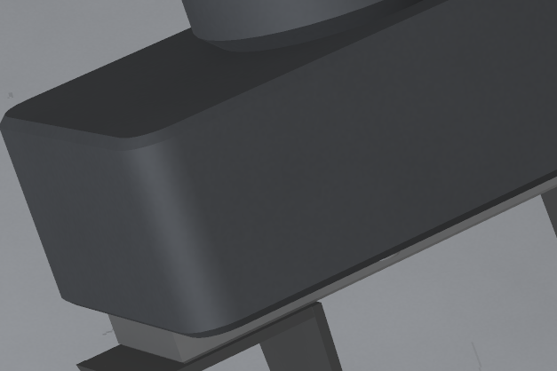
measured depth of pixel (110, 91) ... 62.5 cm
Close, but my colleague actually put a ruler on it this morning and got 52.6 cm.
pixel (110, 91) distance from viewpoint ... 52.6 cm
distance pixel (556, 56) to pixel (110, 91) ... 5.5 cm
